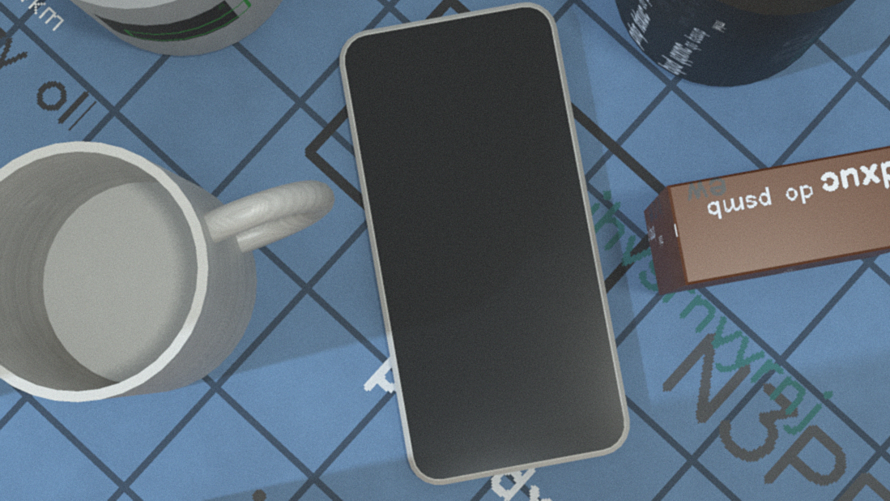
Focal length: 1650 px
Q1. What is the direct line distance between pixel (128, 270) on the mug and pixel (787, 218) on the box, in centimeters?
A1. Approximately 23 cm.

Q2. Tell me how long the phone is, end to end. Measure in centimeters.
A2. My estimate is 15.8 cm.

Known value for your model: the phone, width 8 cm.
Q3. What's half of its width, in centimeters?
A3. That would be 4 cm.

